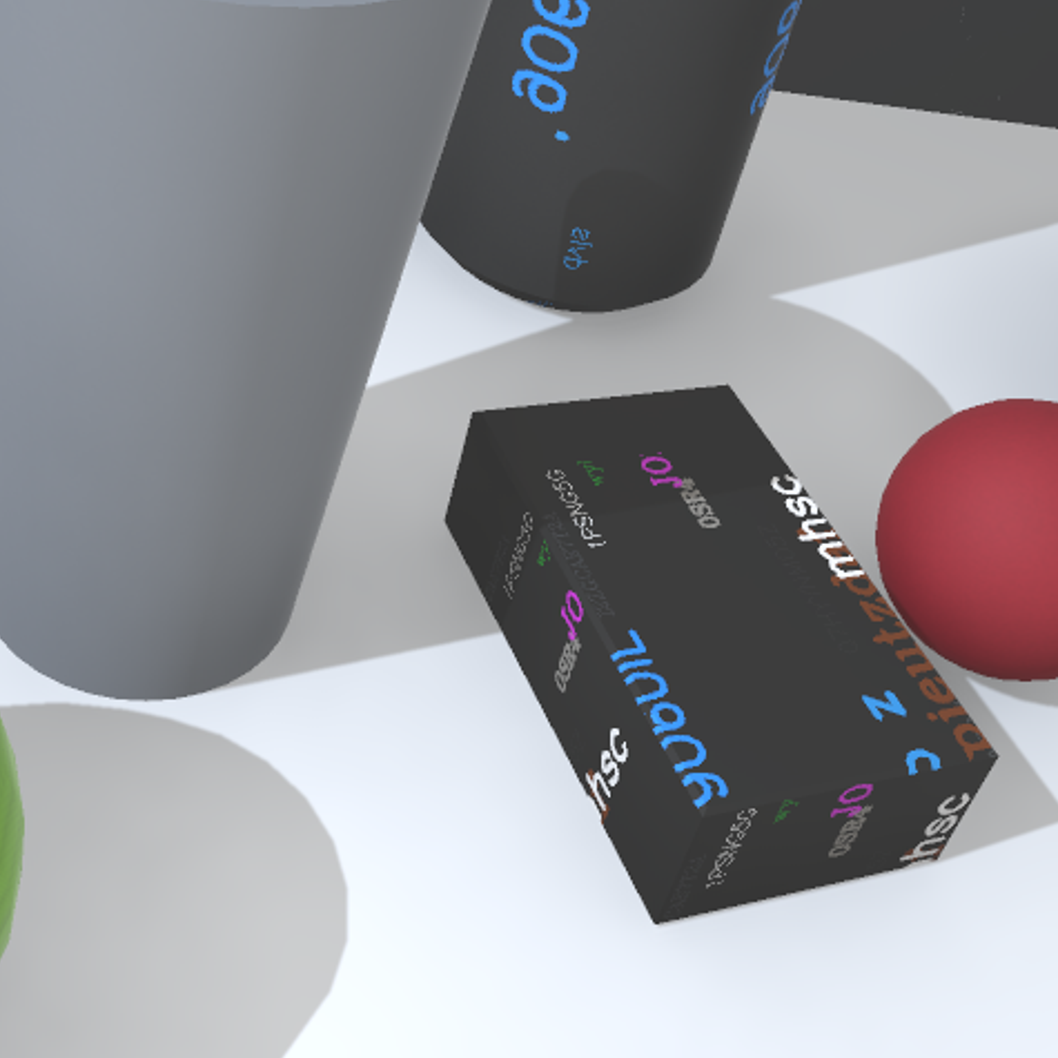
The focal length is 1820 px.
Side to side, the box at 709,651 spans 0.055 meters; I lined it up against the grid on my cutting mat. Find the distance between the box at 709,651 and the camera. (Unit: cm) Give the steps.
Physical size ≈ 5.5 cm (as stated)
Endpoints: (549, 717), (855, 558)
Apparent size = √((855 − 549)² + (717 − 558)²) = 345 px
Depth = focal length × physical size ÷ apparent size = 1820 × 5.5 ÷ 345 = 29.0 cm
